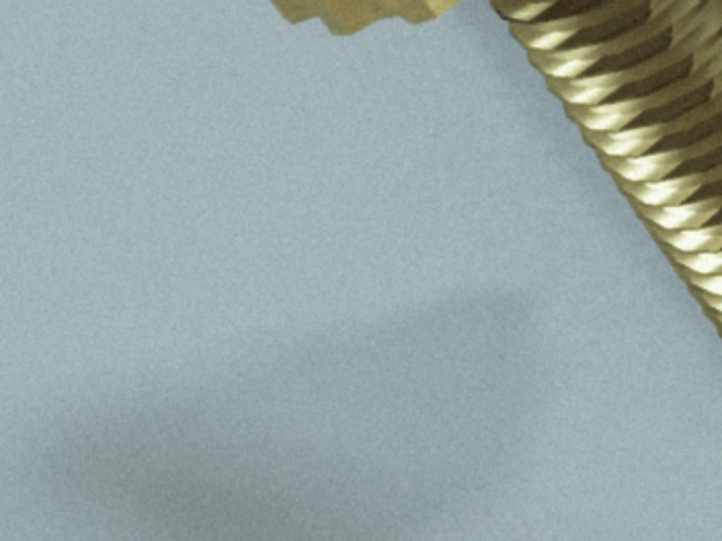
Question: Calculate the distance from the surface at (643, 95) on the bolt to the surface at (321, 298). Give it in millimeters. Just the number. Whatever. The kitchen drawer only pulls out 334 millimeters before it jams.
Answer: 50

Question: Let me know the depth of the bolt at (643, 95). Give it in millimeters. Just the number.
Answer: 97

